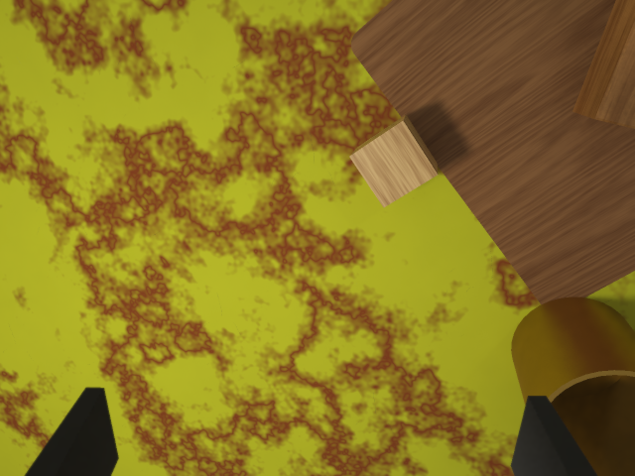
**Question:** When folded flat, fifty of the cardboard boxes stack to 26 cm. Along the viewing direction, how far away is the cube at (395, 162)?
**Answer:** Maybe 32.1 cm.

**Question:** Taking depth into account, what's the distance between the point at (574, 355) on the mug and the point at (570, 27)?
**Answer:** ~19.7 cm

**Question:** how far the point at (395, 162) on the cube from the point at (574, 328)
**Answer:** Looks like 15.5 cm.

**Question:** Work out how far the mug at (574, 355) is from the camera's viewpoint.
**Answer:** 30.2 cm from the camera.

